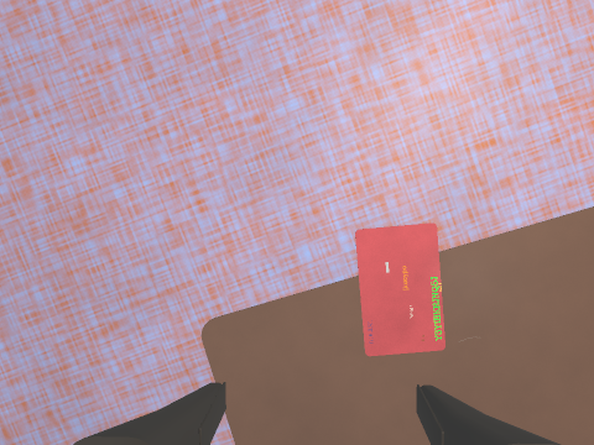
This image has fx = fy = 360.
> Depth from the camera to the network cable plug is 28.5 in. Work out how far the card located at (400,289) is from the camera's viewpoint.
about 9.3 in
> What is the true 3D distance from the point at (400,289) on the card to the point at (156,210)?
about 6.7 in
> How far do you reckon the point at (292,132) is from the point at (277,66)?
about 1.7 in
